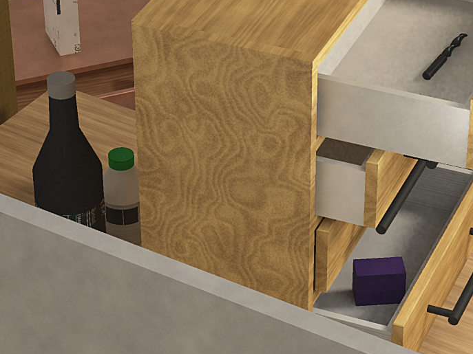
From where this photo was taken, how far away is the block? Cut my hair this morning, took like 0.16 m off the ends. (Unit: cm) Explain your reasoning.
True size: about 5.5 cm
Endpoints: (353, 282), (406, 279)
Size in pixels = sqrt((406 - 353)^2 + (282 - 279)^2) = 53 px
Focal length: about 1860 px
Distance from the camera = focal length * true size / size in pixels = 1860 * 5.5 / 53 = 193.0 cm
